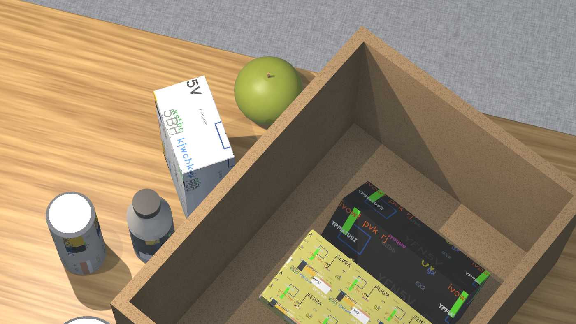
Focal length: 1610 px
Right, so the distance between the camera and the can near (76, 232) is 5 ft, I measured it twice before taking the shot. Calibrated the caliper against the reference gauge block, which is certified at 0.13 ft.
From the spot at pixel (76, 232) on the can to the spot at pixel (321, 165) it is 1 ft.
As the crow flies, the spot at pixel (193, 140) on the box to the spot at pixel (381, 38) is 3 ft.
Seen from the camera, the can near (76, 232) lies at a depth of 5 ft.
